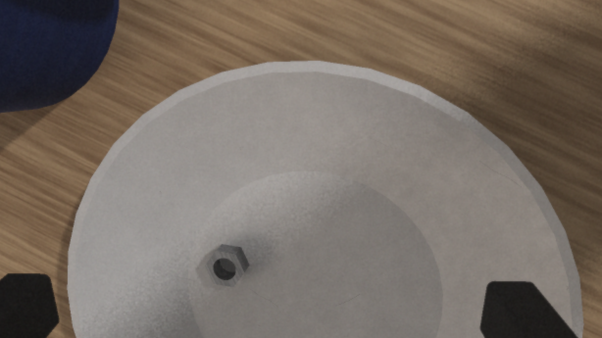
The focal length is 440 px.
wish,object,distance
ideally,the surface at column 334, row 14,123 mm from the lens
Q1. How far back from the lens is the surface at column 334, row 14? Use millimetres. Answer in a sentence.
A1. It's roughly 143 mm from the lens.

